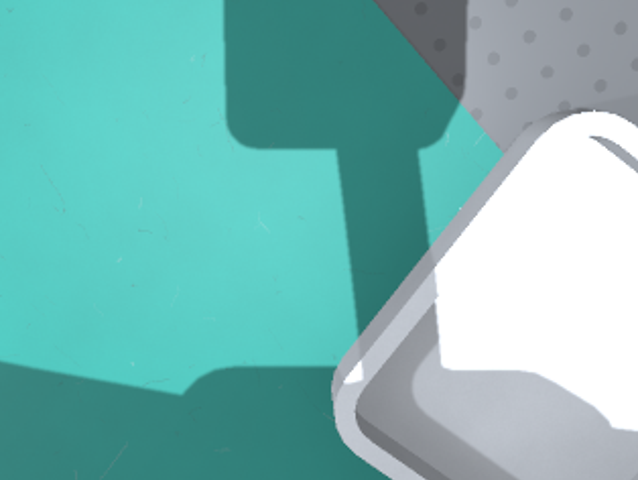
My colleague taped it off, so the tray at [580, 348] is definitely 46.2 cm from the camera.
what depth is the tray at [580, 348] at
46.2 cm.
